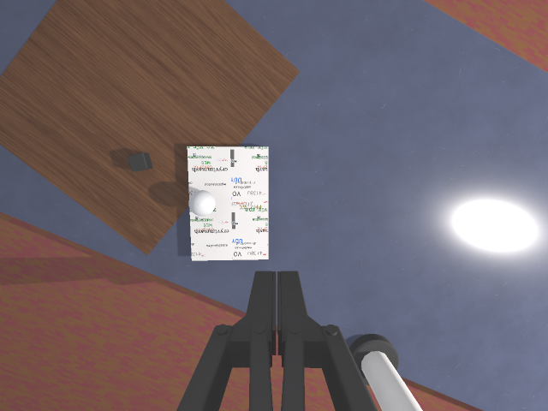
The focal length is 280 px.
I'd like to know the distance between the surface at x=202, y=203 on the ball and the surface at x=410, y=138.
About 358 millimetres.

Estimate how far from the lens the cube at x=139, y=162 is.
About 424 millimetres.

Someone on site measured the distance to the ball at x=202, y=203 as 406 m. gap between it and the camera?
Roughly 406 millimetres. The 406 m figure must have the wrong number or unit.

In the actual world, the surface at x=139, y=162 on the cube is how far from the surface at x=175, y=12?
About 234 millimetres.

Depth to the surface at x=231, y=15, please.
About 427 millimetres.

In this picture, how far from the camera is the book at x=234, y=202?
About 448 millimetres.

